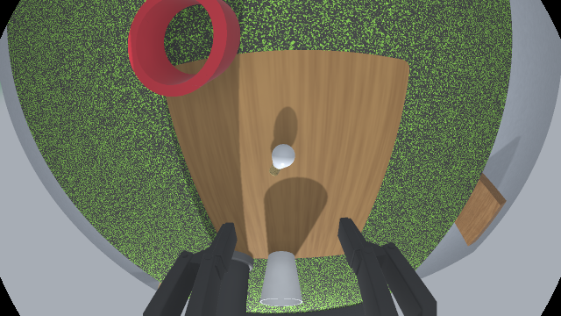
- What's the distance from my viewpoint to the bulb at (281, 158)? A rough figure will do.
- The range from the camera to the bulb at (281, 158) is 20 cm.
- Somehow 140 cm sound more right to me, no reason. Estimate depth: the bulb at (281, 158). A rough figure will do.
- The bulb at (281, 158) is at a depth of 20 cm.
